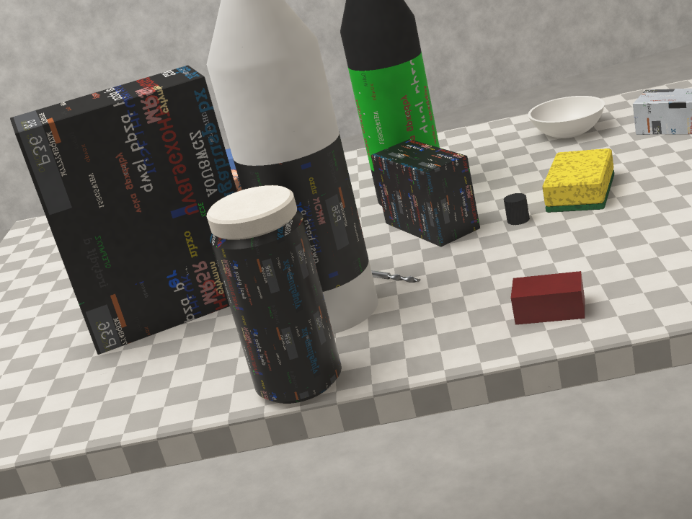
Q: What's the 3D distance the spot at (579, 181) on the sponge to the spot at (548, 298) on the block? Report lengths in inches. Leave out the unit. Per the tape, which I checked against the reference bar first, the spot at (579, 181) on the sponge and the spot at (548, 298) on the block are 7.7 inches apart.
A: 7.7
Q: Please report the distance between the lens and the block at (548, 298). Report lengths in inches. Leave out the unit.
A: 28.6
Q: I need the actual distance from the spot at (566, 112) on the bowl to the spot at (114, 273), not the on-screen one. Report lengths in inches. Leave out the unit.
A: 21.1
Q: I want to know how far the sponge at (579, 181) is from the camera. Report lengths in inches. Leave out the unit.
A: 34.8
